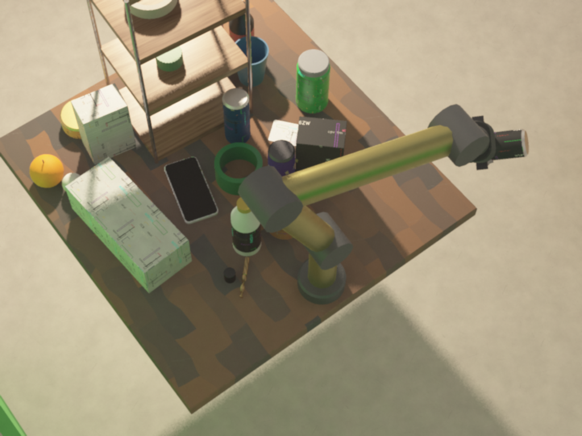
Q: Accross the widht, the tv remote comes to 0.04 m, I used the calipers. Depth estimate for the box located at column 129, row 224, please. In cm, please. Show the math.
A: Real size ≈ 12.4 cm
Opposite edges: (105, 244), (152, 202)
Size in the image = sqrt((152 - 105)^2 + (244 - 202)^2) = 63 px
Focal length ≈ 1040 px
Distance = focal length * real size / size in the image = 1040 * 12.4 / 63 = 204.7 cm
